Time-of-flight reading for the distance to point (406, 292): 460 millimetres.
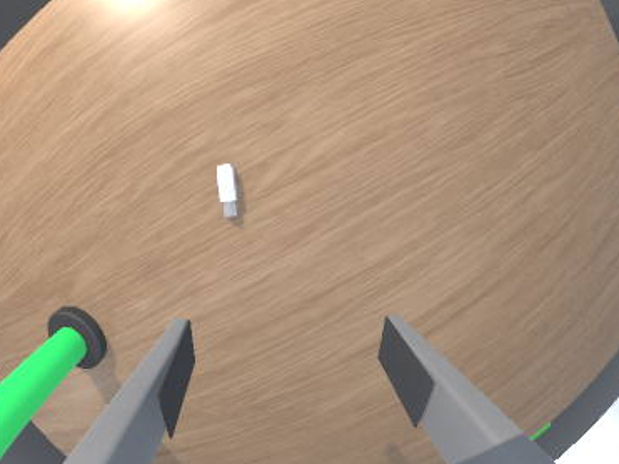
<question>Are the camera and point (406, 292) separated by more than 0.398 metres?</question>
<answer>Yep.</answer>
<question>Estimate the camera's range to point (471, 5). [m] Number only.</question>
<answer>0.372</answer>
